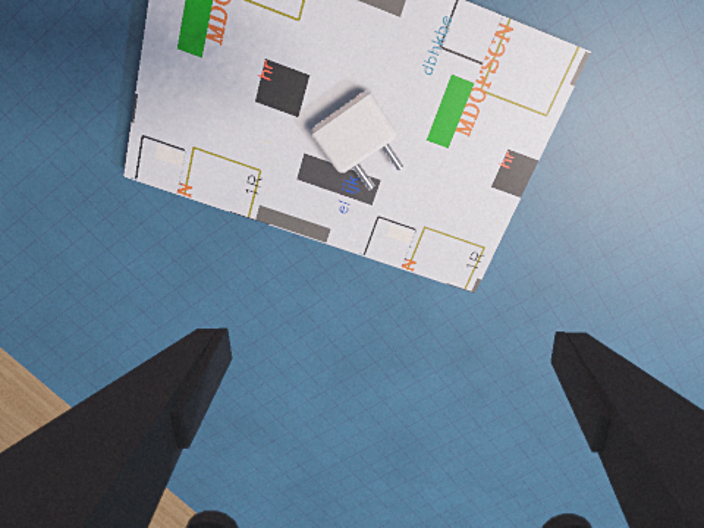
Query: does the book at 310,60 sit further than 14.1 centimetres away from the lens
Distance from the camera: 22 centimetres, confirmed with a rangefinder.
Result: Yes.
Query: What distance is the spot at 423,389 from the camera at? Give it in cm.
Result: 29.7
